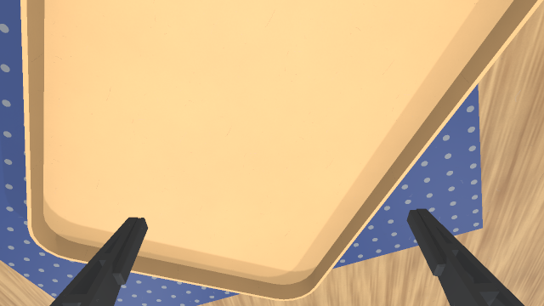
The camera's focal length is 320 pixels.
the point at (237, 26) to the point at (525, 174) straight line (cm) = 21.5
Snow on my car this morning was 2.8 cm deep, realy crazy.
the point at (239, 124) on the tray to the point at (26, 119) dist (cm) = 10.9
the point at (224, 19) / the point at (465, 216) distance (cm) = 21.8
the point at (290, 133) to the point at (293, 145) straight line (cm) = 0.9
